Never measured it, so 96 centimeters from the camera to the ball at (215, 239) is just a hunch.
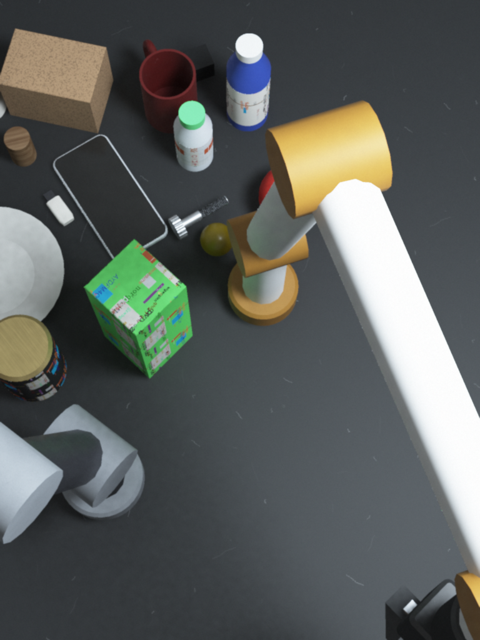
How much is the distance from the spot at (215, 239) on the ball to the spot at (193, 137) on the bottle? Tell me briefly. Estimated: 12.1 centimeters.
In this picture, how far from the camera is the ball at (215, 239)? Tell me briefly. Looks like 125.9 centimeters.
